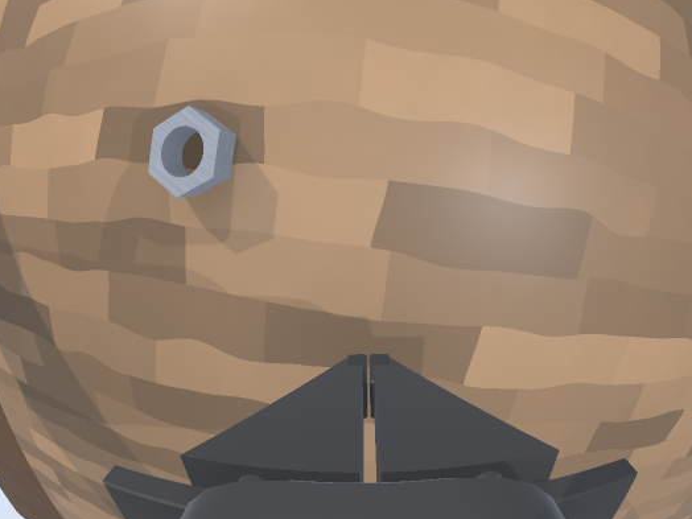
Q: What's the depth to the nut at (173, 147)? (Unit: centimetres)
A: 10.3 centimeters.
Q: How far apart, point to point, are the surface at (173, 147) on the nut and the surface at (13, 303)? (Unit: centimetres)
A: 15.6 centimeters.
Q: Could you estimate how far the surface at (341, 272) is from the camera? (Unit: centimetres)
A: 11.4 centimeters.
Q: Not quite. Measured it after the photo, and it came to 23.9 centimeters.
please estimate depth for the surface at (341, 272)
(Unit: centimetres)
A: 23.9 centimeters.
